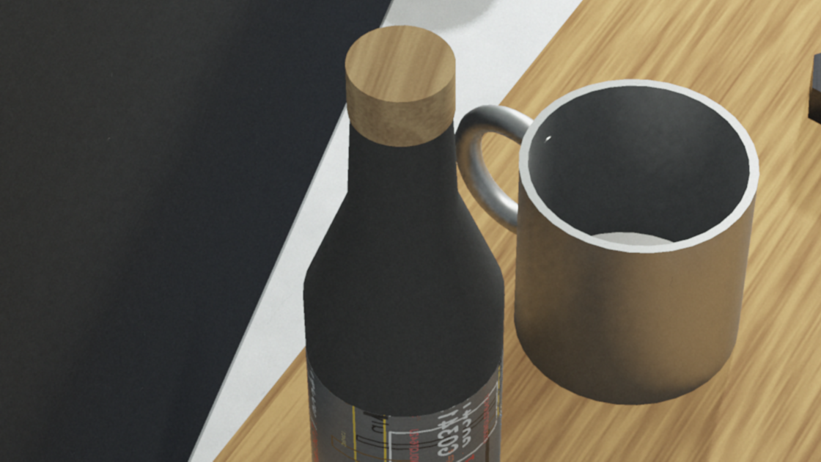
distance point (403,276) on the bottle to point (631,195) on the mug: 232 mm
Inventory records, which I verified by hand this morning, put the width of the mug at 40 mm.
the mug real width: 40 mm
